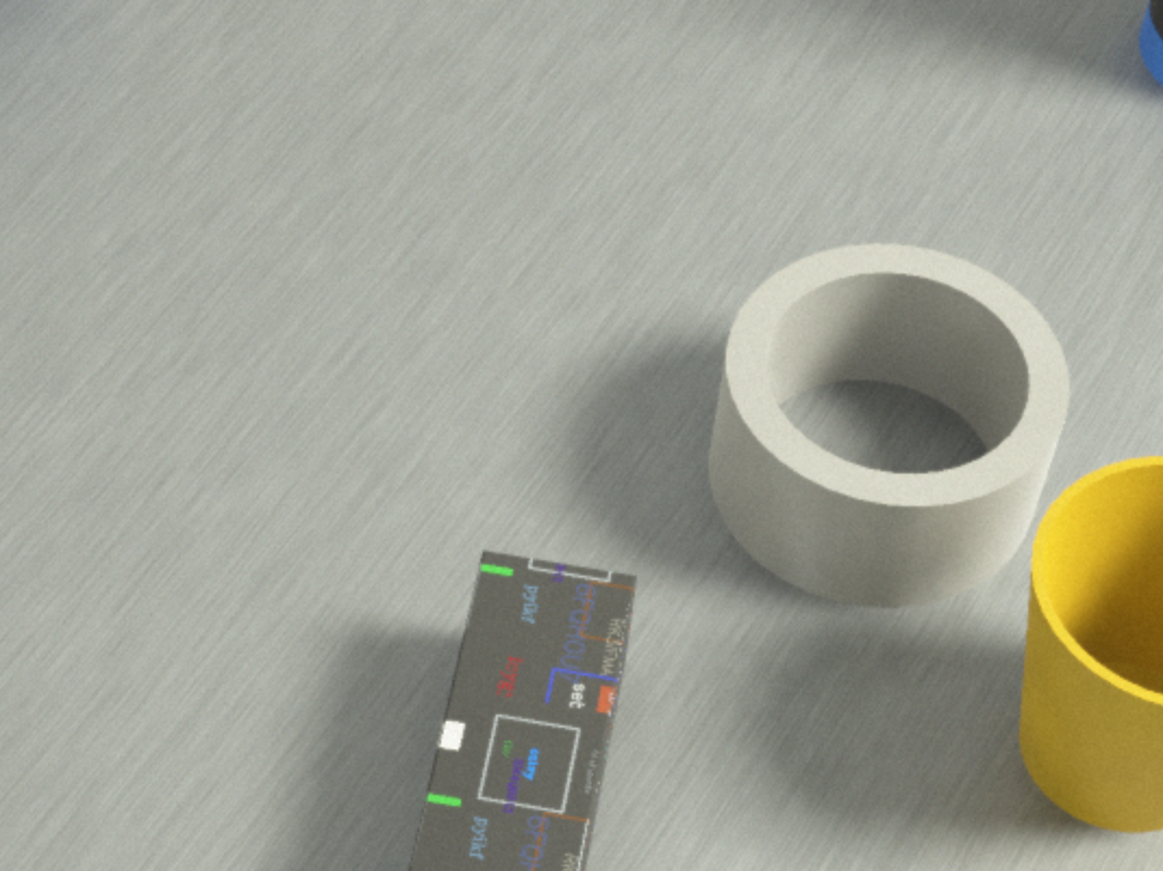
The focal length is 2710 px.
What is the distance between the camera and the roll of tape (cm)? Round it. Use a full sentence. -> The roll of tape has a depth from the camera of 82 cm.
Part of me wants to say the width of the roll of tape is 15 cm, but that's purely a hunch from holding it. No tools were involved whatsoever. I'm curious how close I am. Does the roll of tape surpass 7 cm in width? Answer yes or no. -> yes
